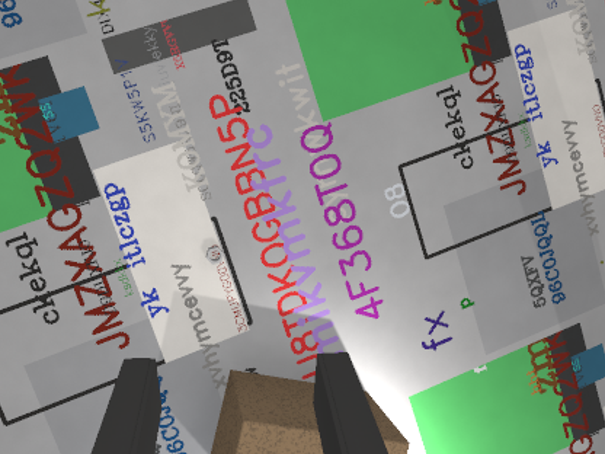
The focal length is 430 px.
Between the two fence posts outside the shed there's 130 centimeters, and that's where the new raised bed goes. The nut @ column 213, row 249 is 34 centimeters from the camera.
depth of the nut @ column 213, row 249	34 centimeters
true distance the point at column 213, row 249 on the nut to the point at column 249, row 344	9 centimeters
